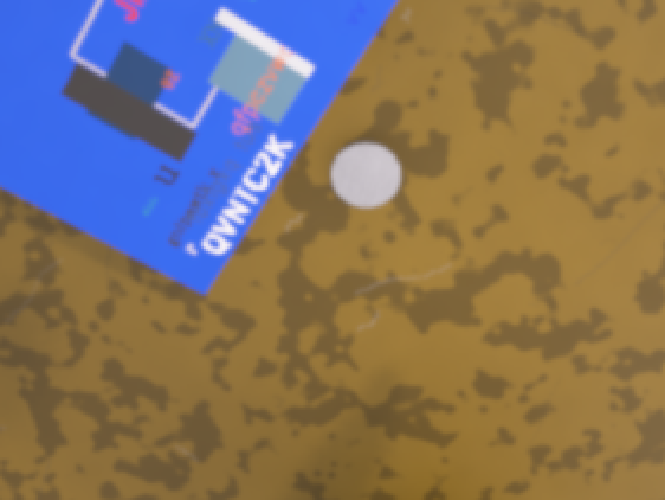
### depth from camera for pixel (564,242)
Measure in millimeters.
227 mm

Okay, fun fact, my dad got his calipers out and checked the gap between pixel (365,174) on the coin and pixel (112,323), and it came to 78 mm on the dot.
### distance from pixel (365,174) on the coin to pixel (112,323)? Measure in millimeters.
78 mm

